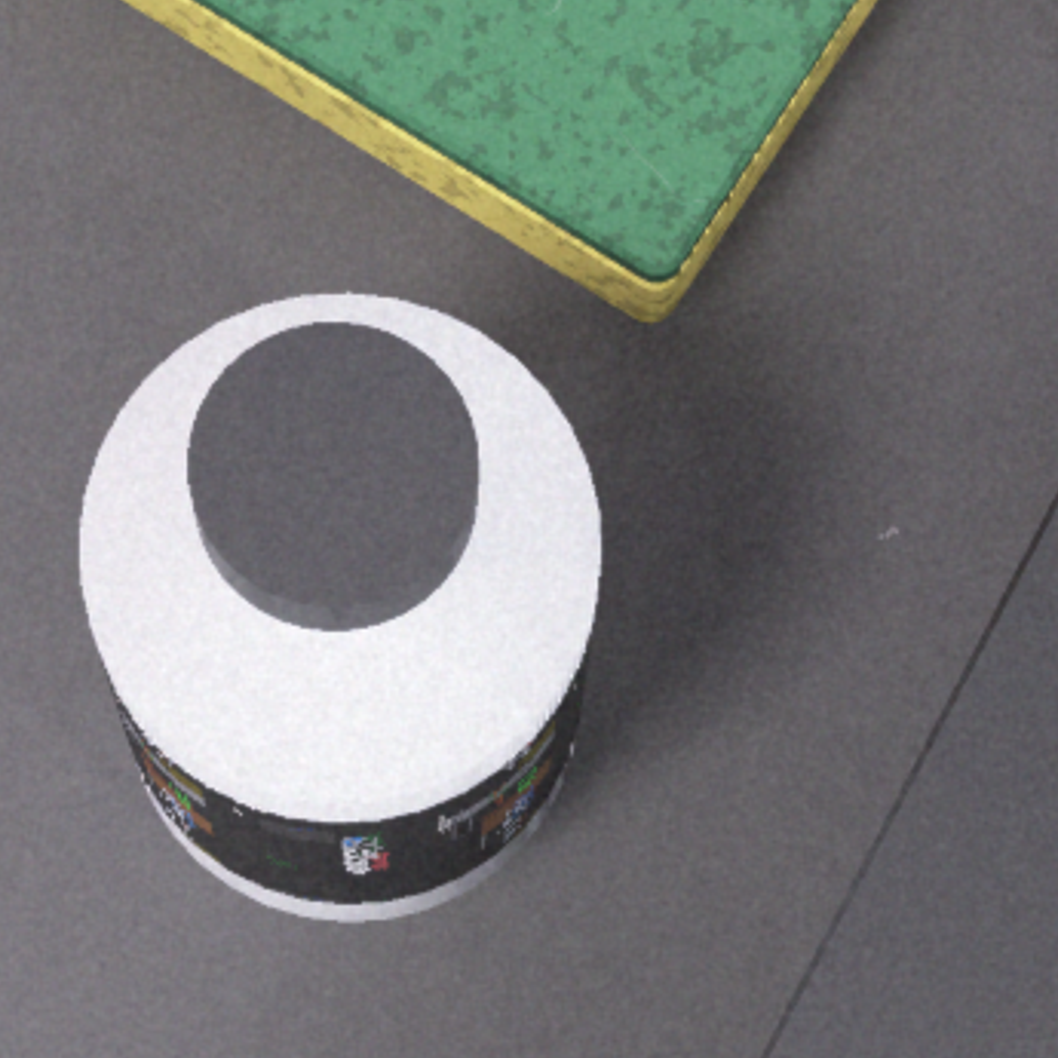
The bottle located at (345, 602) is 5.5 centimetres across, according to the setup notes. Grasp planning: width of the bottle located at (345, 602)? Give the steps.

Real span ≈ 5.5 cm (given)
There's nothing to calculate: the width is 5.5 cm.
